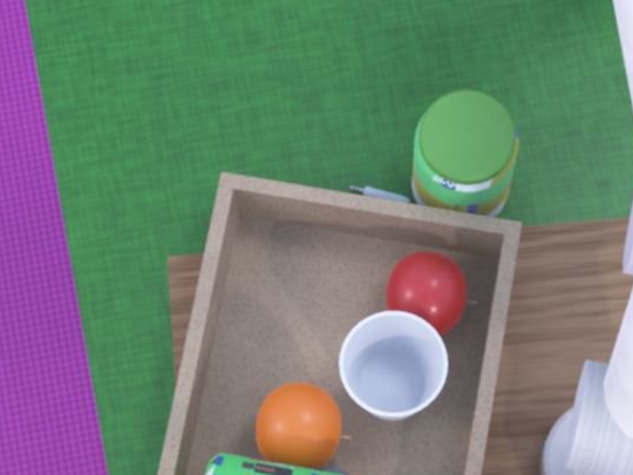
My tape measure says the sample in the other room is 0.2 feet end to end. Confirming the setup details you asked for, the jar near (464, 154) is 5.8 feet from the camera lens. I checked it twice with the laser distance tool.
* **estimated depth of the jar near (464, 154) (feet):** 5.8
